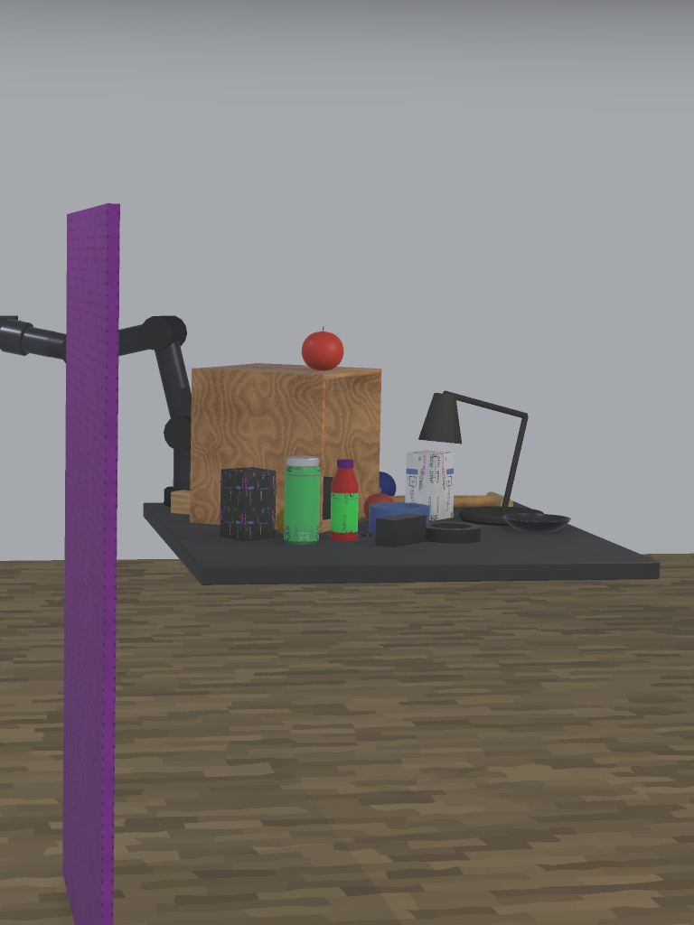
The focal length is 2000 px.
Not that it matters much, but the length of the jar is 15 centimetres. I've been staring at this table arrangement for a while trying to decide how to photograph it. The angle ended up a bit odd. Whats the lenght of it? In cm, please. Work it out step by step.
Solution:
Real size: about 15.0 cm (your figure)
So the length is 15.0 cm.
